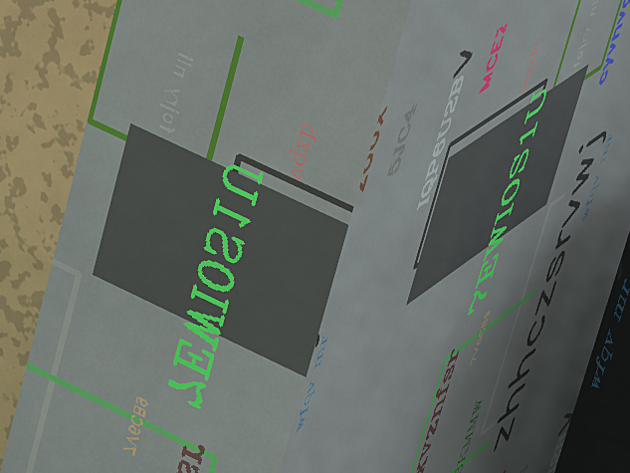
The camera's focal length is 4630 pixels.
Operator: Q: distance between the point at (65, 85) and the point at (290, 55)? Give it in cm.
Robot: Approximately 23.8 cm.
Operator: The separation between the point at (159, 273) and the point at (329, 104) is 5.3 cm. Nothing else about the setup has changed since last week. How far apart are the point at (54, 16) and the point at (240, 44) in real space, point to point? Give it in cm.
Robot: Approximately 21.3 cm.
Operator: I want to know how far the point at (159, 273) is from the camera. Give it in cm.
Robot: Approximately 87.2 cm.
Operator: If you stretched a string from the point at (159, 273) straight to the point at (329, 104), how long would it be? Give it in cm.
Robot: 5.3 cm.
